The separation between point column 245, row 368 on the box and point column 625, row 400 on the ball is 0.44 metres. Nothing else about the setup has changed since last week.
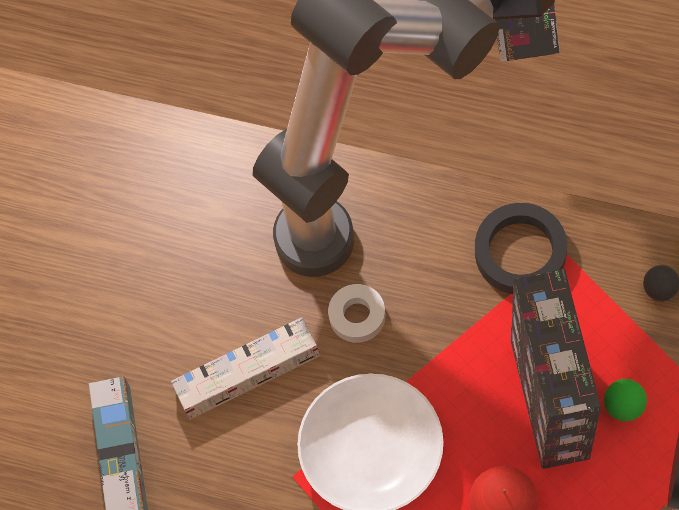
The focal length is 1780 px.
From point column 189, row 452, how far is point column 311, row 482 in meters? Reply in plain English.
Straight line: 0.16 metres.
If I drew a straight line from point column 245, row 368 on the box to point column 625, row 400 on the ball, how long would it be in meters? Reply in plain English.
According to the information above, 0.44 metres.
